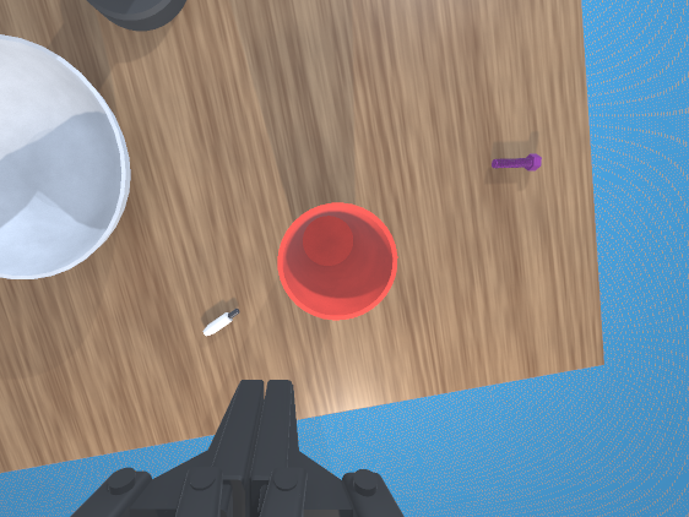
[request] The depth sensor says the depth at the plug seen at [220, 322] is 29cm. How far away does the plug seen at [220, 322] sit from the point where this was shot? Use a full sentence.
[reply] The camera is separated from the plug seen at [220, 322] by 29cm.
